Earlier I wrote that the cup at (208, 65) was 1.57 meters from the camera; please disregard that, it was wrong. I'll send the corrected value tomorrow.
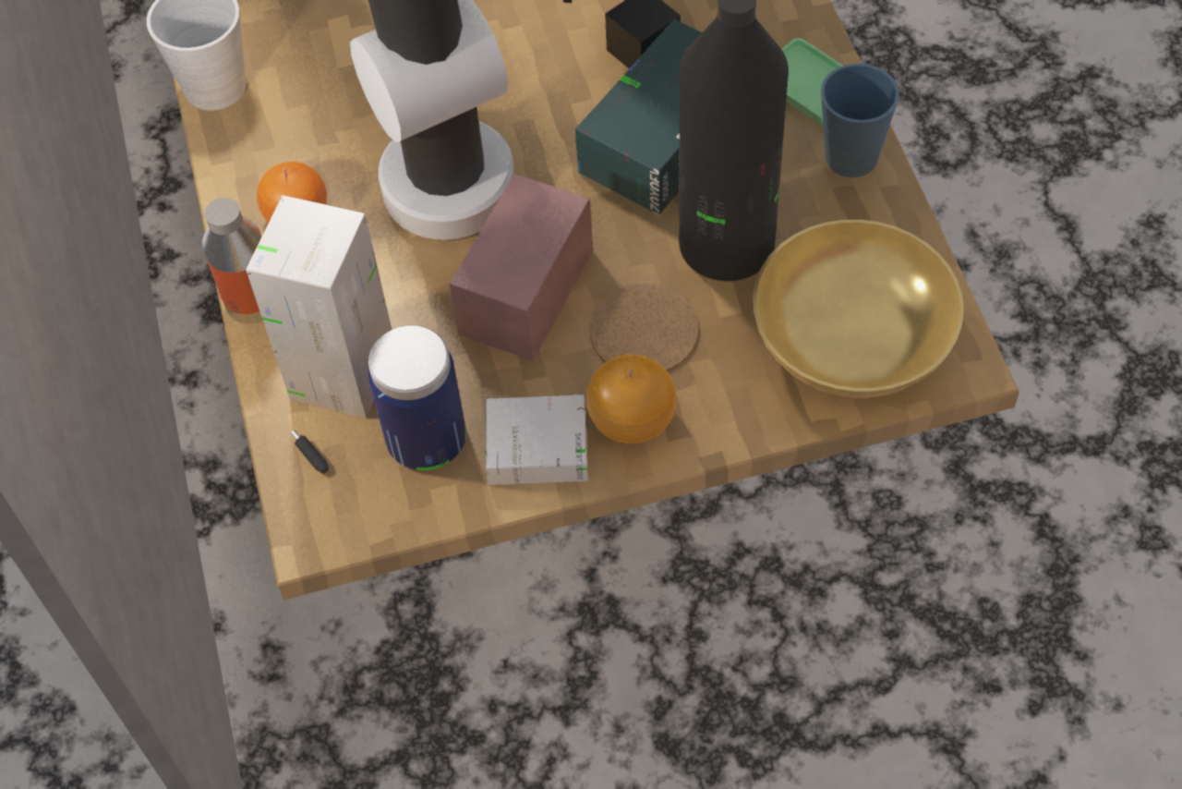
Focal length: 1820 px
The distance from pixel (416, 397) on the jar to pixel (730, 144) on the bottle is 0.33 meters.
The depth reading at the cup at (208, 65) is 1.71 meters.
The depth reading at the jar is 1.45 meters.
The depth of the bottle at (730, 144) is 1.48 meters.
